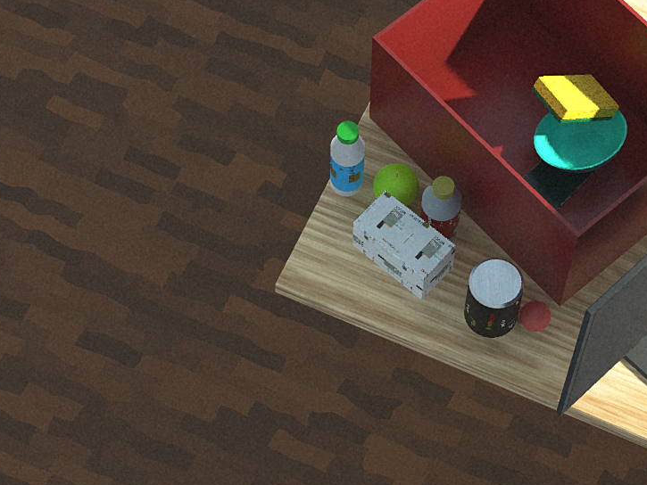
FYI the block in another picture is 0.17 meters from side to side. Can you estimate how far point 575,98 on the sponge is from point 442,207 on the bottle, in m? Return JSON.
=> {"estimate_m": 0.25}
